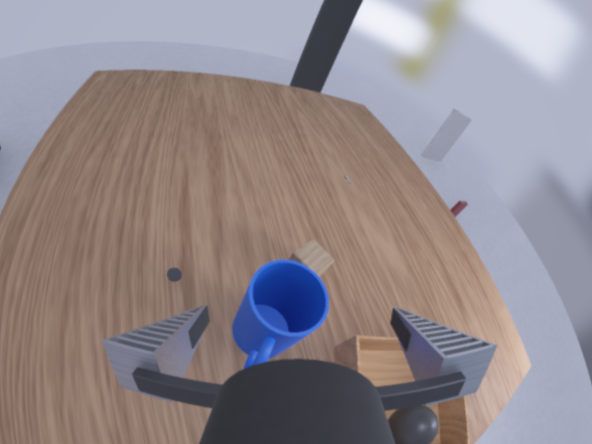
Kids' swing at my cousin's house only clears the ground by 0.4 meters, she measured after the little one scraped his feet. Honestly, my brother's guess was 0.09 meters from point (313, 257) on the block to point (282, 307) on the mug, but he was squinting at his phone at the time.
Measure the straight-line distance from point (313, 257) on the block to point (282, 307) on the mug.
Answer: About 0.076 meters
